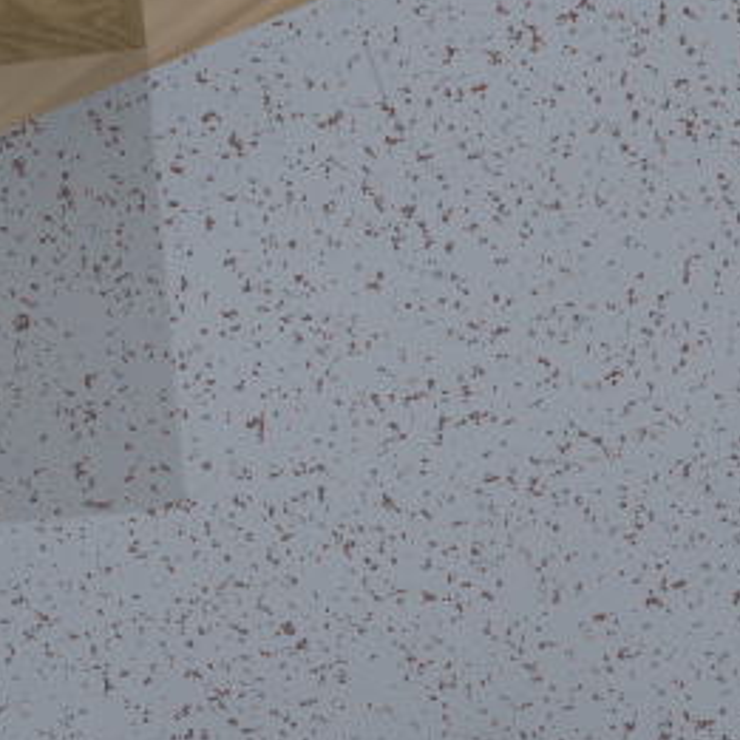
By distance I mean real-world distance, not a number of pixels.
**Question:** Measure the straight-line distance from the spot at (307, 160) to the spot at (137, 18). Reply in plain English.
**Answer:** I'd say 3.3 centimeters.

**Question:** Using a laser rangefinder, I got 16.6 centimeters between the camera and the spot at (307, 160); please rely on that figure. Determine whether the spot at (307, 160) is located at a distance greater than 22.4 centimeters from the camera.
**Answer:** No.

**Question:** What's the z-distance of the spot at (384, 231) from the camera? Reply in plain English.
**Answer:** That's 16.6 centimeters.

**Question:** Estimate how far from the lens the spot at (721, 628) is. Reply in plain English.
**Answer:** It's 16.4 centimeters away.

